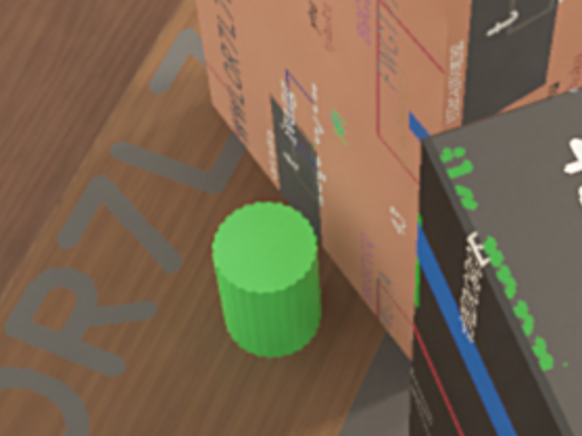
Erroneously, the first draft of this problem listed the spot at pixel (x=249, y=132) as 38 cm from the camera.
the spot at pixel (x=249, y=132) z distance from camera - 36.5 cm
